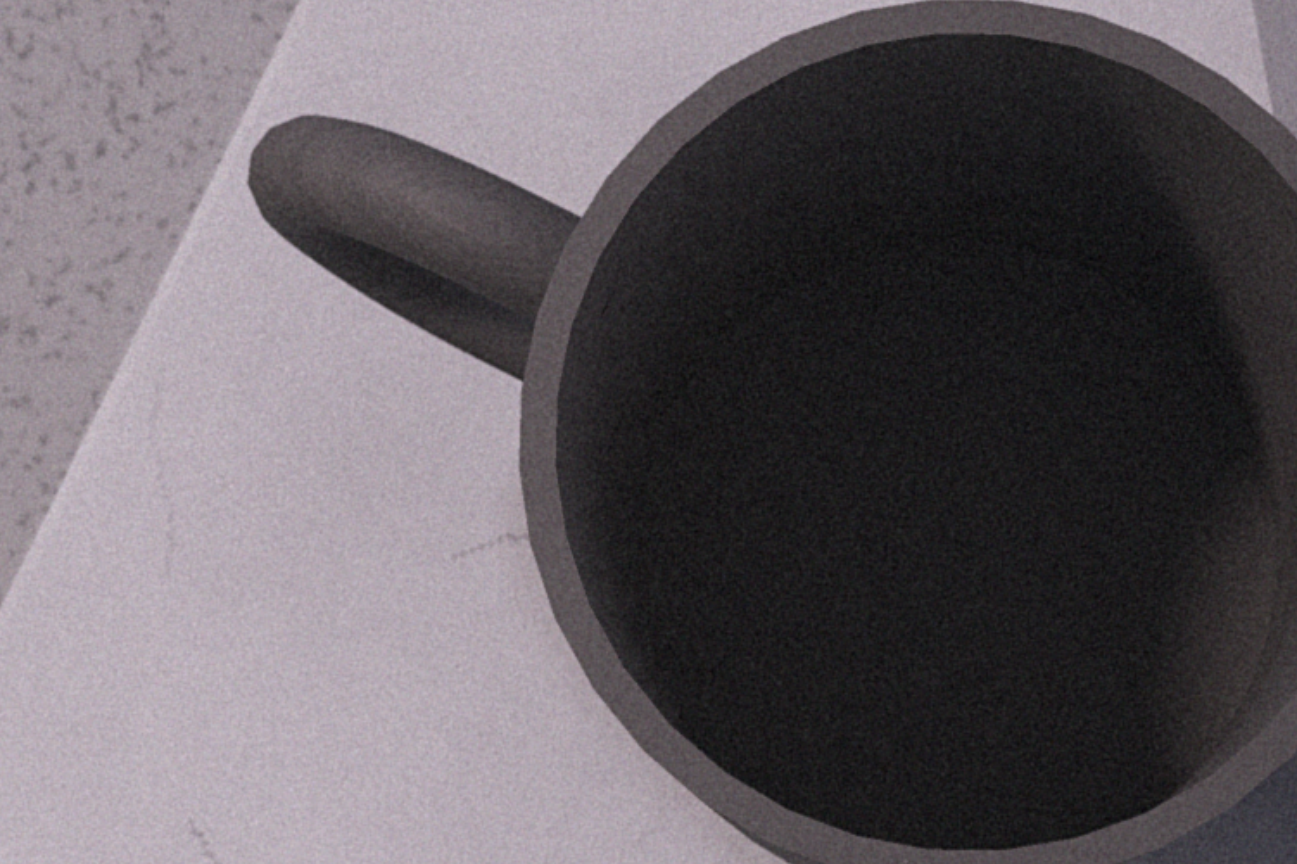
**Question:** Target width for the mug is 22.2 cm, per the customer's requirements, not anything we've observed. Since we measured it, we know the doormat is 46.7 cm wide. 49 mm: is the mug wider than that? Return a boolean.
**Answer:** true

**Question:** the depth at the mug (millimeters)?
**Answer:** 349 mm

